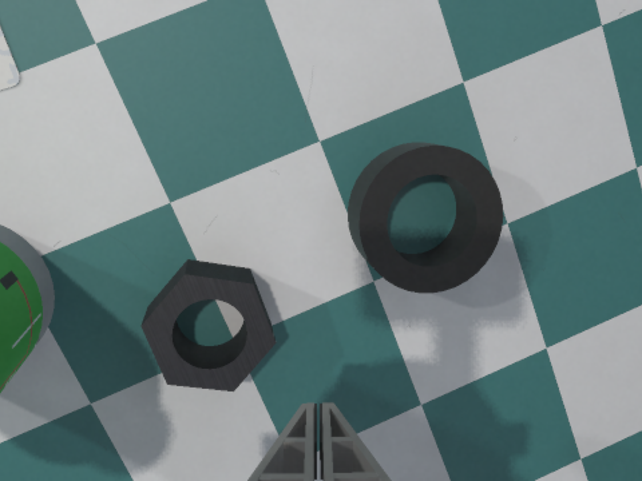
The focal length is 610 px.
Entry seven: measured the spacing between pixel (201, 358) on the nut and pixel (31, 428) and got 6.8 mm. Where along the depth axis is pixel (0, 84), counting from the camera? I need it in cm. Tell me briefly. It's roughly 19.4 cm from the lens.
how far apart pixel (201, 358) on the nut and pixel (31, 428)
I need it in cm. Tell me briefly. 6.8 mm can't be right. It looks like about 6.8 cm.
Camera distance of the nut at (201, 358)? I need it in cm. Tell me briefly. Looks like 21.2 cm.
